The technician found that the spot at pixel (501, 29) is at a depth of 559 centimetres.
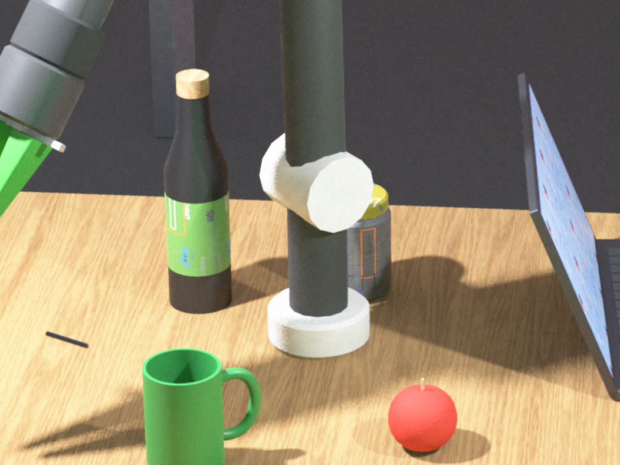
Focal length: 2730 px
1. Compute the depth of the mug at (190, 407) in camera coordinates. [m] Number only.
2.27
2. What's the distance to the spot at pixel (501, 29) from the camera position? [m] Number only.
5.59
